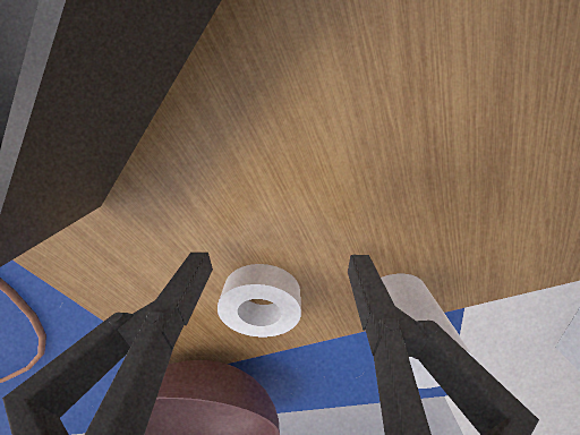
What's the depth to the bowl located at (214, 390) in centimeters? 17.4 cm
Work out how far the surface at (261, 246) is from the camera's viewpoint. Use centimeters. 14.7 cm
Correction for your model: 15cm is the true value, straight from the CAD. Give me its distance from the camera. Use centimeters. 15 cm
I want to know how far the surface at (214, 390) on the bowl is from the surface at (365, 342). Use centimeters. 14.5 cm
